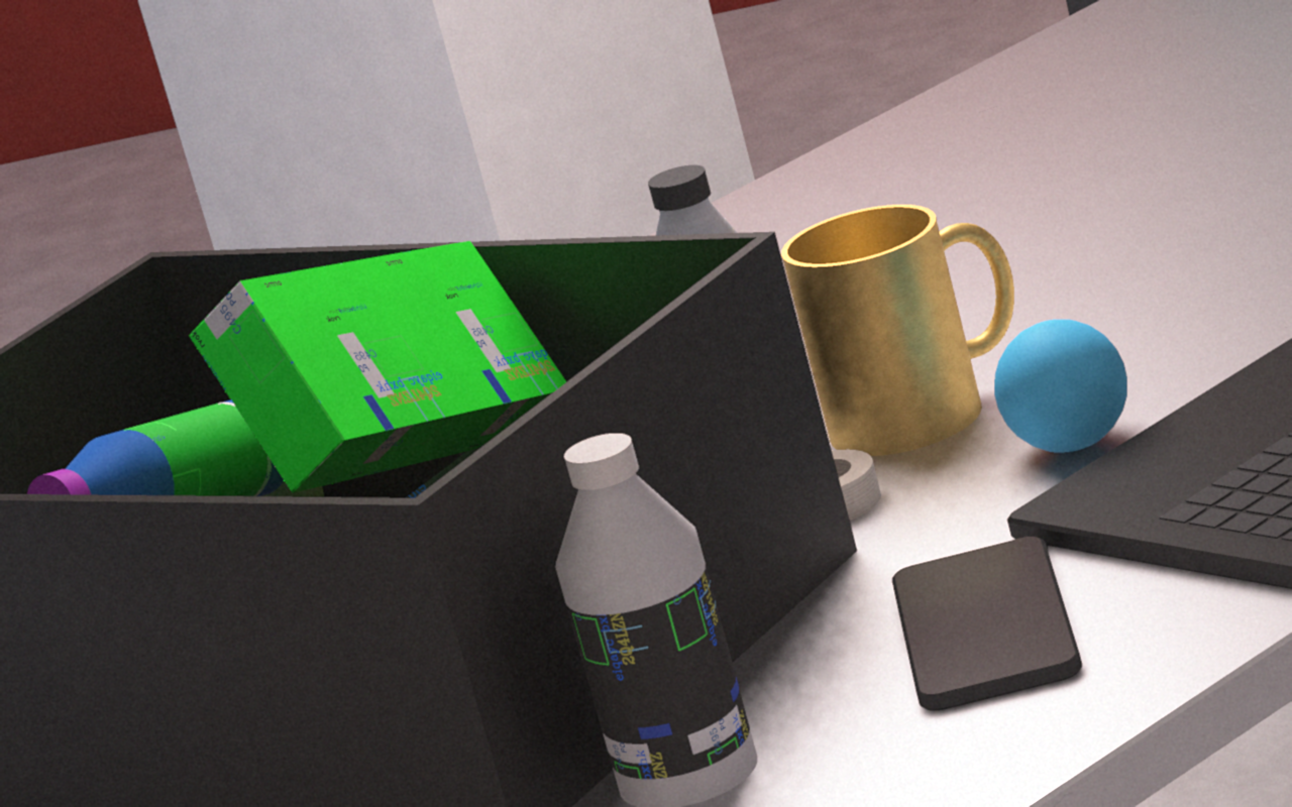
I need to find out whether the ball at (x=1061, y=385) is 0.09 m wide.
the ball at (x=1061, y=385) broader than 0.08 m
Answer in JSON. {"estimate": false}
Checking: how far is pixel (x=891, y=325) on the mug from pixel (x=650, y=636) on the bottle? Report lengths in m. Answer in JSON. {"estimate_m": 0.38}
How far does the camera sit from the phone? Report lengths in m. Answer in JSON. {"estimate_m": 2.02}
